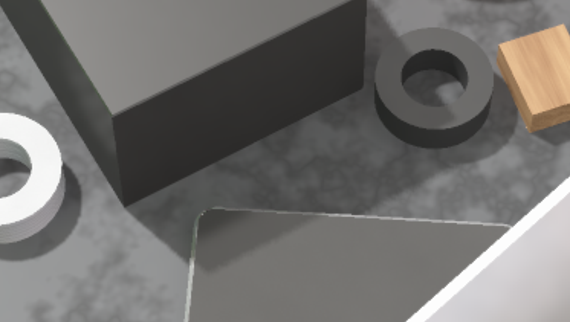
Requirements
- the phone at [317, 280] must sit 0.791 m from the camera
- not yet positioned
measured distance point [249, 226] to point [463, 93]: 0.12 m.
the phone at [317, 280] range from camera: 1.088 m.
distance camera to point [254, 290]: 1.085 m.
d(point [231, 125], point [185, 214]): 0.047 m.
